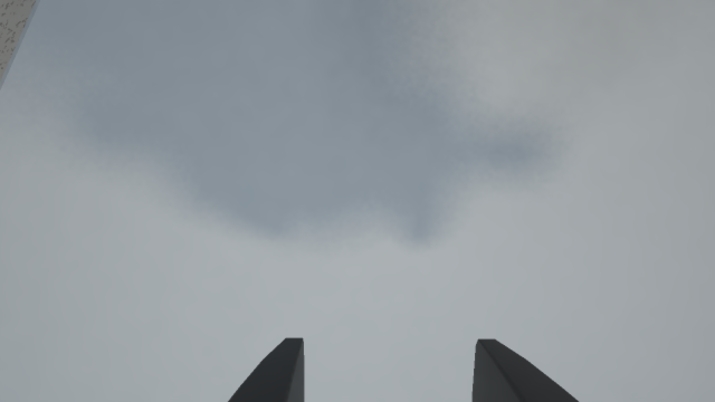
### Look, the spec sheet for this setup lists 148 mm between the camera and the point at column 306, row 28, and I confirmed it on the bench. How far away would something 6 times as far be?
888 mm.

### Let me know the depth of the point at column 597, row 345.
Around 200 mm.

